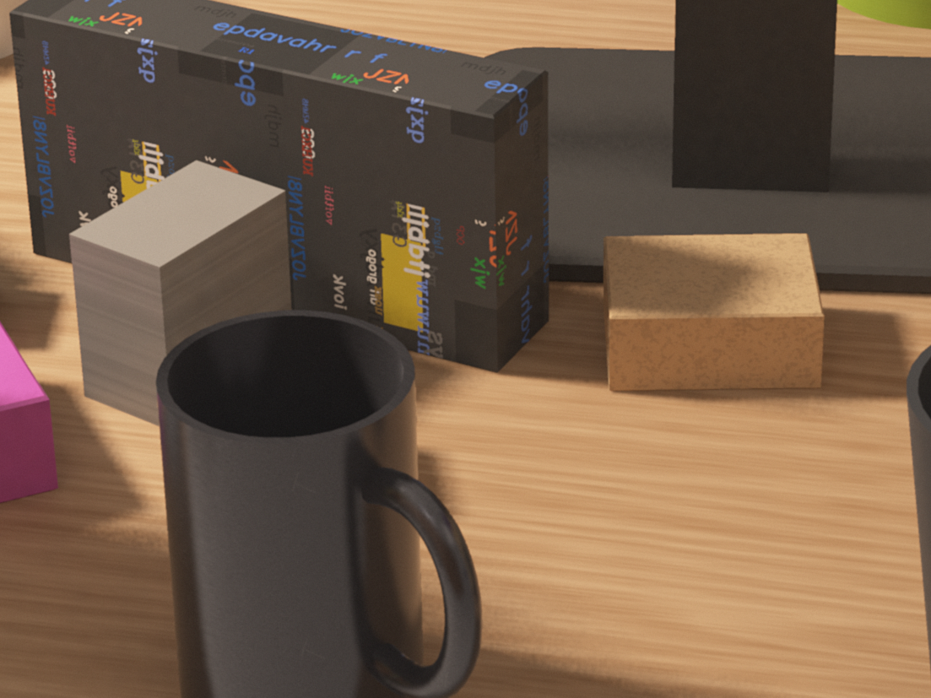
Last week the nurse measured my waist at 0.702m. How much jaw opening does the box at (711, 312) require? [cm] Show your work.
Depth ≈ 99.1 cm
Edge pixels: (603, 313), (822, 310)
Apparent span = √((822 − 603)² + (313 − 310)²) = 219 px
Focal length ≈ 3120 px
Real span = depth × apparent span / focal length = 99.1 × 219 / 3120 = 7.0 cm
